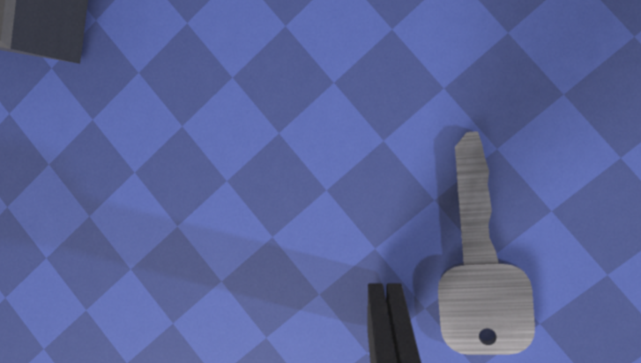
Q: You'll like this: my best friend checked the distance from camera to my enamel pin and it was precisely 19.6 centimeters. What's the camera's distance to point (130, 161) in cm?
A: 13.9cm
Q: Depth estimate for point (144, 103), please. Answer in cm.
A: 13.7cm
